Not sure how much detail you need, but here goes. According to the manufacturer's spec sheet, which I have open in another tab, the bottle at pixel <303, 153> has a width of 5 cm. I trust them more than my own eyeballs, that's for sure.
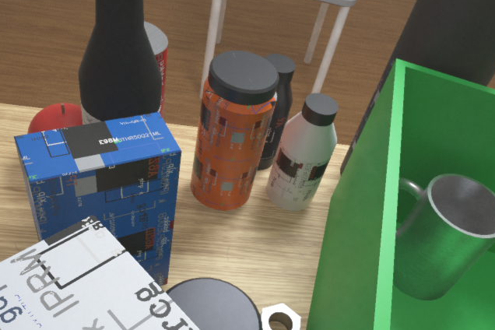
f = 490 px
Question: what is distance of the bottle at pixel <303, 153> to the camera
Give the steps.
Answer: Physical size = 5.0 cm (as stated)
Edge pixels: (279, 141), (328, 161)
Size in pixels = √((328 - 279)² + (161 - 141)²) = 53 px
Depth = focal length × physical size / size in pixels = 490 × 5.0 / 53 = 46.2 cm
